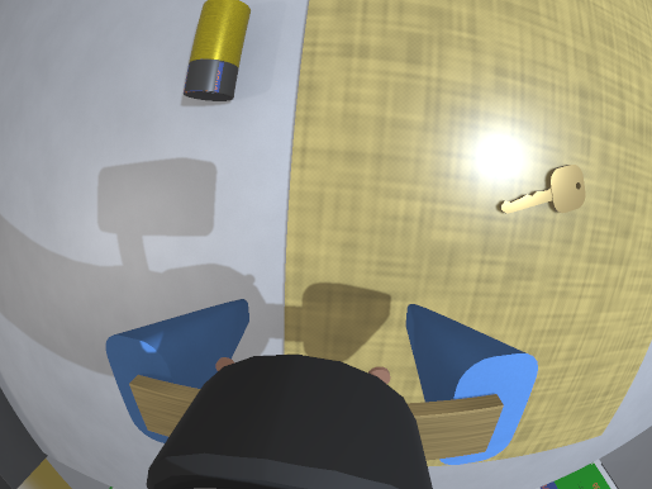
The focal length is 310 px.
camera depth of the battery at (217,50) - 115 mm
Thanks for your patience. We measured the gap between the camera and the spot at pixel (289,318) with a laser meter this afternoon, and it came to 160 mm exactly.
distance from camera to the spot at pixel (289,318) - 160 mm
